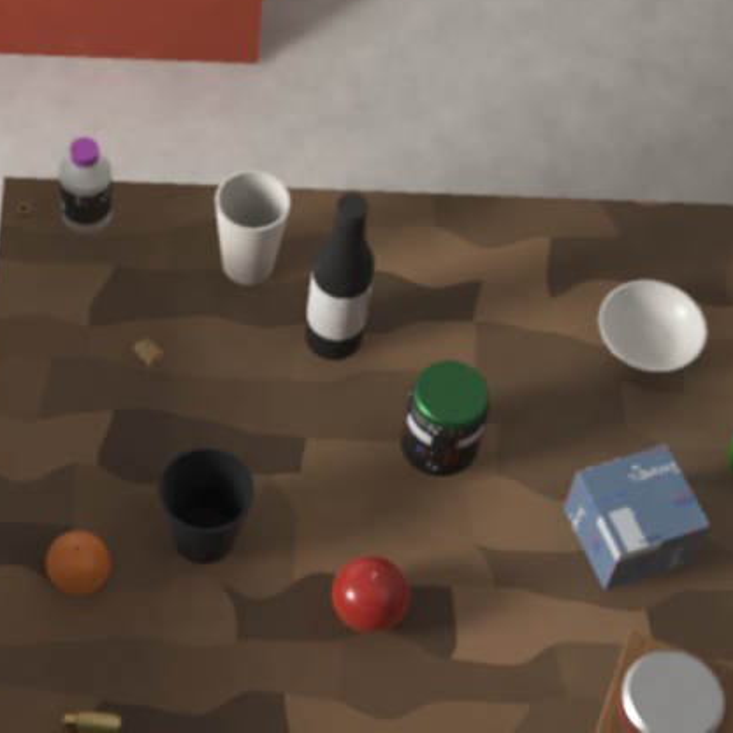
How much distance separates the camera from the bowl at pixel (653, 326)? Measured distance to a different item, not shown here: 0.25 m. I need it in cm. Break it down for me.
Physical span: about 11.1 cm
Opposite edges: (603, 301), (701, 350)
Apparent span = sqrt((701 - 603)^2 + (350 - 301)^2) = 110 px
Focal length: about 2070 px
Distance = focal length * physical span / apparent span = 2070 * 11.1 / 110 = 208.9 cm
